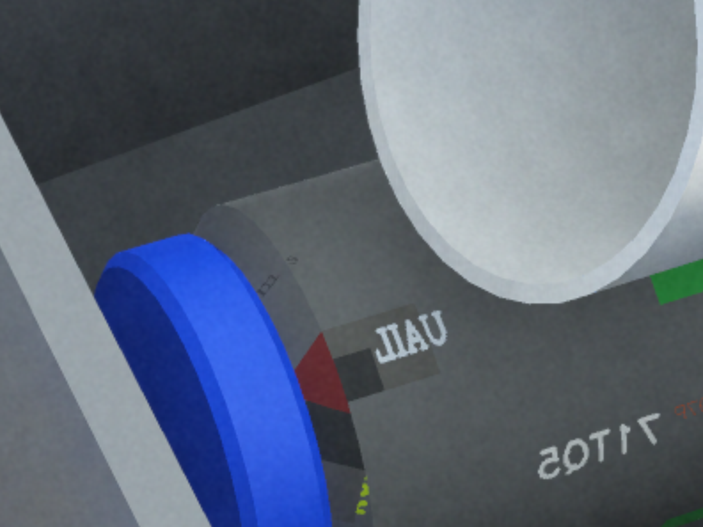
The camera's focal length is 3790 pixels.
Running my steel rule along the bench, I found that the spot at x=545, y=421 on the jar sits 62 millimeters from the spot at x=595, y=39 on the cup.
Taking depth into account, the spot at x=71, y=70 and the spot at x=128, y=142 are 29 millimeters apart.
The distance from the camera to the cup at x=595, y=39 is 609 millimeters.
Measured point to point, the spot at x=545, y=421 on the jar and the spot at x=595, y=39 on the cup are 62 millimeters apart.
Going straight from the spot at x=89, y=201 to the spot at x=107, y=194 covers 4 millimeters.
